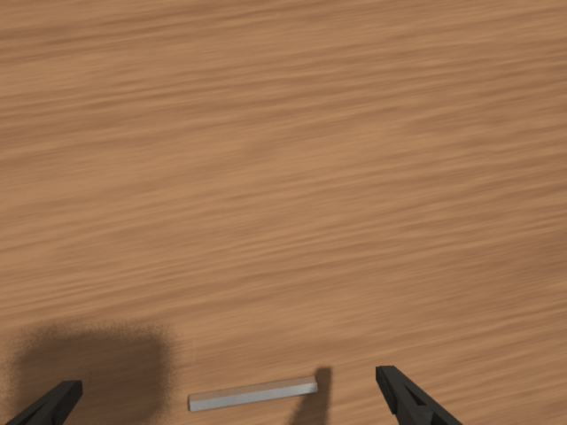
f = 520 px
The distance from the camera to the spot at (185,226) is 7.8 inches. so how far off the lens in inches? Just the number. 7.8
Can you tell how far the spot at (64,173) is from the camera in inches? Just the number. 7.6
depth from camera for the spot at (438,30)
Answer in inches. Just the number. 8.4
